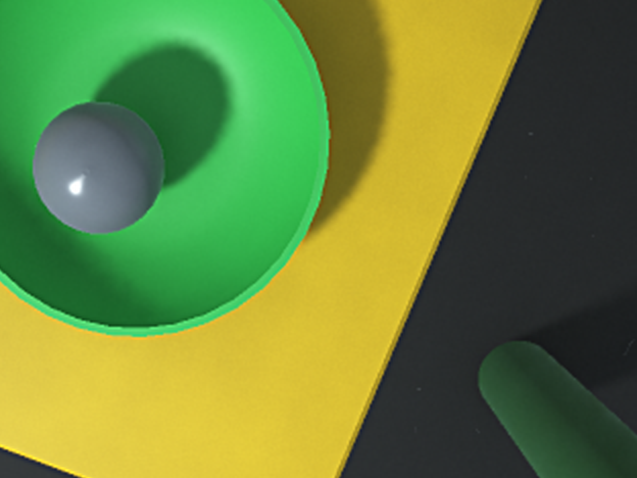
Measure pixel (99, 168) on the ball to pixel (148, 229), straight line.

5 cm

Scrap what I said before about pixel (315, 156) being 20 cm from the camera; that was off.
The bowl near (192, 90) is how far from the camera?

34 cm

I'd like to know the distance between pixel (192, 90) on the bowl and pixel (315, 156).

5 cm

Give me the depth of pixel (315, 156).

32 cm

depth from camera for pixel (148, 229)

35 cm

